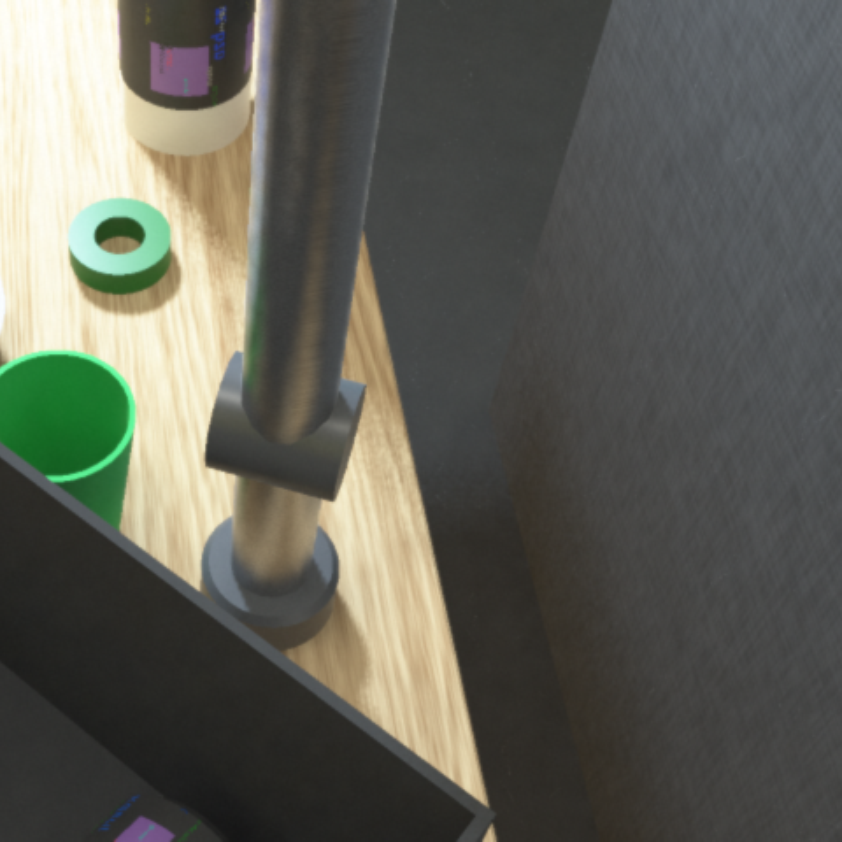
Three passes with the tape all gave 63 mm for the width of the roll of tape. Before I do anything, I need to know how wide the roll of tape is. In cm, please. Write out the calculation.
Actual size ≈ 6.3 cm (given)
So the width is 6.3 cm.
